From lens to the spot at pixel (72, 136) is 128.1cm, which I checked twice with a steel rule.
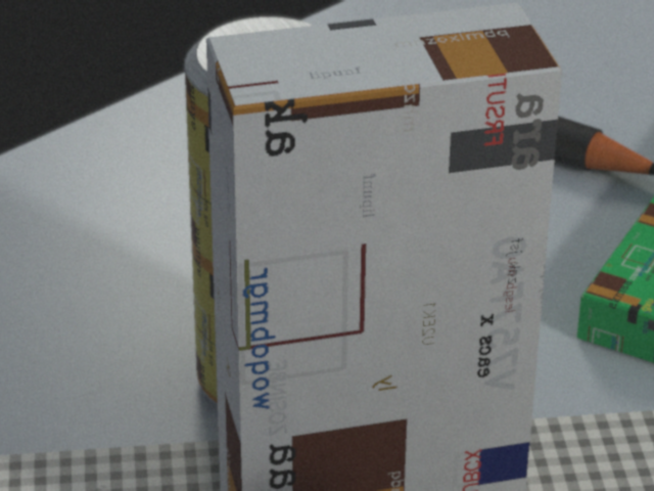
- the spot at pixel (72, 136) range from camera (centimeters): 128.1
